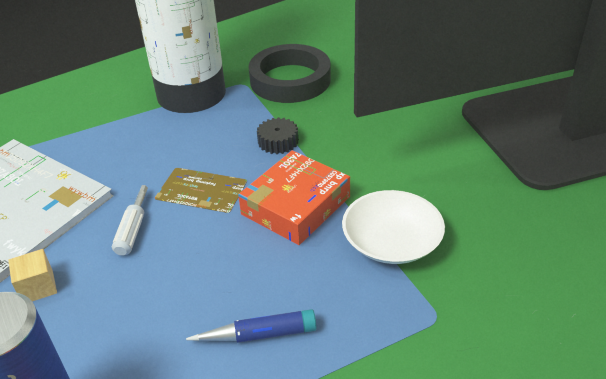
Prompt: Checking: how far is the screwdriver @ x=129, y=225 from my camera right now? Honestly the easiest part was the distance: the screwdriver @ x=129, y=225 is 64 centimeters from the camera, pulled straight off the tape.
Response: 64 centimeters

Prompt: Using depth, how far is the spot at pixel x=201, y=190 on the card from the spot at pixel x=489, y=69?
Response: 31.9 centimeters

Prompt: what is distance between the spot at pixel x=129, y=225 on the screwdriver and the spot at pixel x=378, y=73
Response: 27.8 centimeters

